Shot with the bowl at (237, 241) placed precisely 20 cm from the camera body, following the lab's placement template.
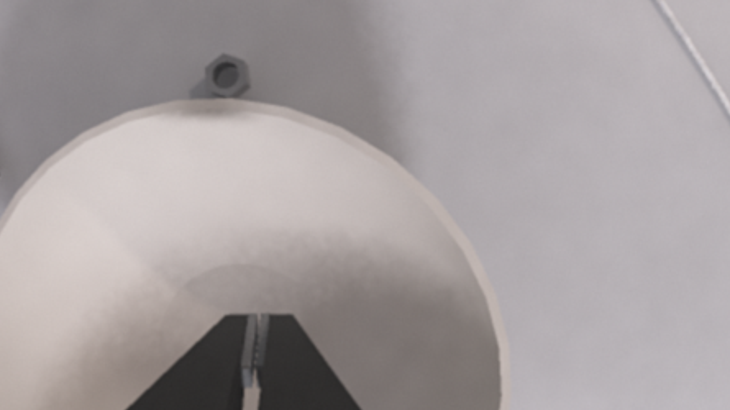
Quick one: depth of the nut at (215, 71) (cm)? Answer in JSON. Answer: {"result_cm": 19.8}
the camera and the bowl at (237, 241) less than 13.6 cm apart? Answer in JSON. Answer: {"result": false}
